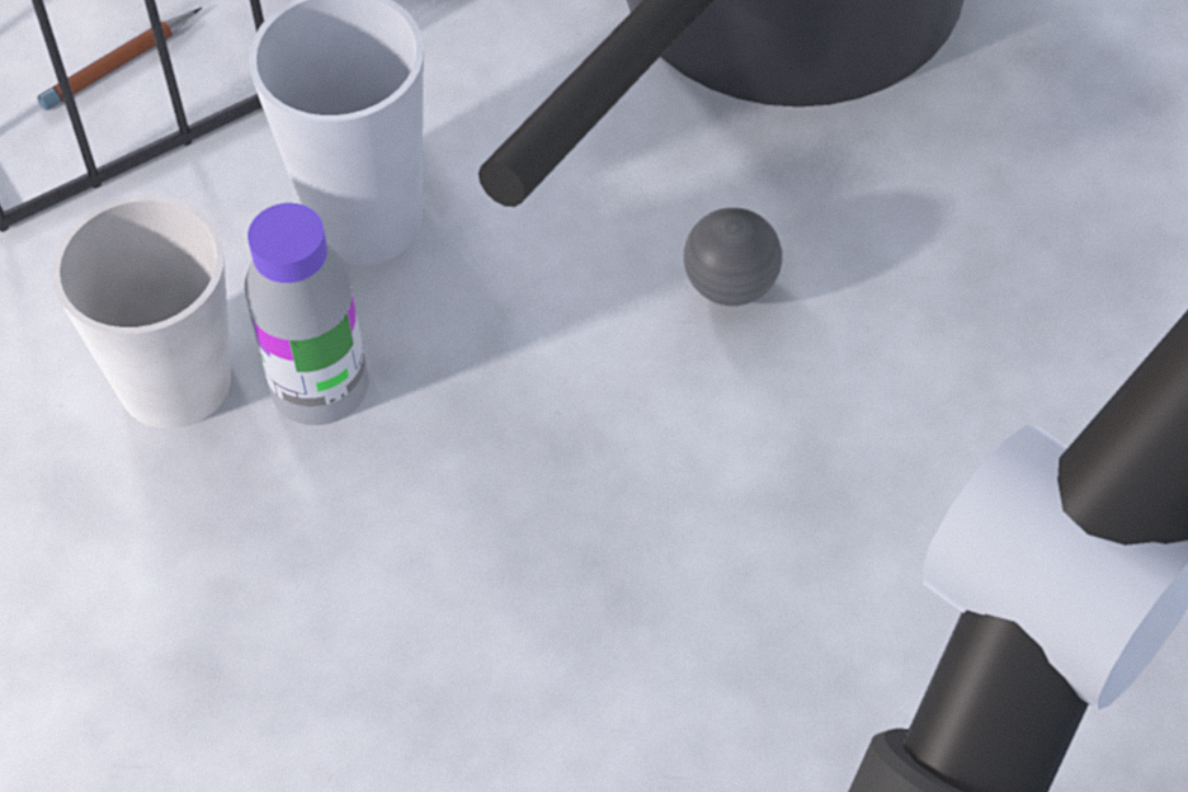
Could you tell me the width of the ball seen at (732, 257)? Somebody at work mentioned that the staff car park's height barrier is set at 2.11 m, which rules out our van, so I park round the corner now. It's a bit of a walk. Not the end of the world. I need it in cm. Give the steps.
Depth ≈ 103.8 cm
Edge pixels: (684, 256), (782, 256)
Apparent span = 782 - 684 = 98 px
Focal length ≈ 2440 px
Physical span = depth · apparent span / focal length = 103.8 · 98 / 2440 = 4.2 cm
